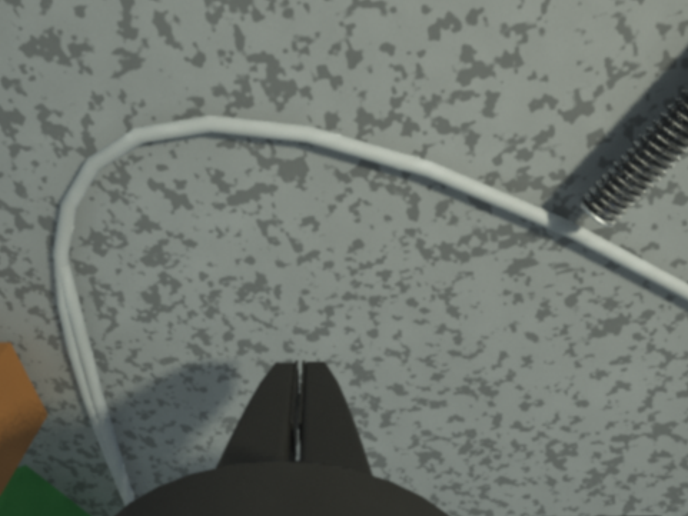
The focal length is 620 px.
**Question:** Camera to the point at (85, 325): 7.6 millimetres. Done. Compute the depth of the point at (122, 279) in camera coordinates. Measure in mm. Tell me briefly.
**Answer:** The depth is 178 millimetres.

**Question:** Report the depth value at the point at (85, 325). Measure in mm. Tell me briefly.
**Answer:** 7.6 millimetres can't be right. It looks like about 187 millimetres.

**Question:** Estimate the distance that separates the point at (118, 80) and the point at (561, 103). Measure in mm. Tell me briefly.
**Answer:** Somewhere around 101 millimetres.

